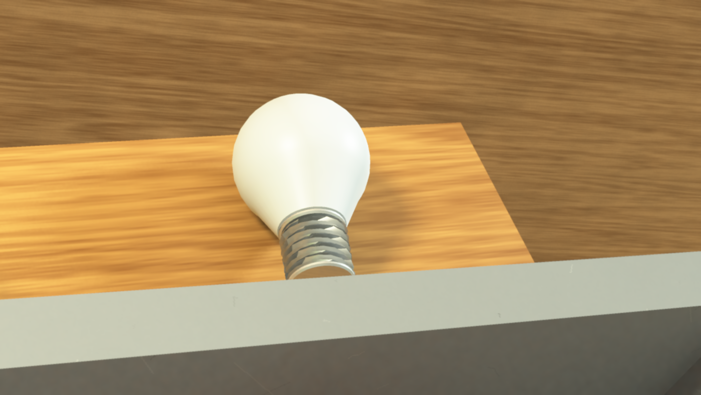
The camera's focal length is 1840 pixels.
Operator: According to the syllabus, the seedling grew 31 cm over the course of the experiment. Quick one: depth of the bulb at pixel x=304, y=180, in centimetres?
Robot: About 44 centimetres from the camera.
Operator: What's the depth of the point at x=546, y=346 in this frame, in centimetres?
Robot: Depth: 38.6 centimetres.
